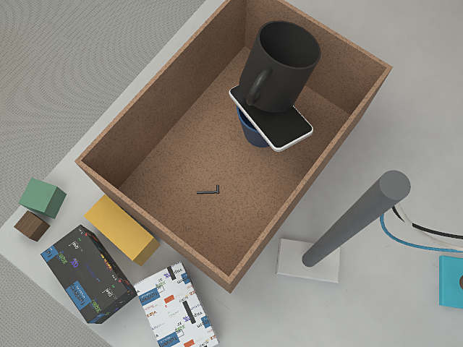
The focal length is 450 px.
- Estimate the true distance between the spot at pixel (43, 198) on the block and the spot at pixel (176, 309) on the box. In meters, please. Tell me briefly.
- Close to 0.276 meters.
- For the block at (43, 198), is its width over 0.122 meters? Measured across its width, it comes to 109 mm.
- Nope
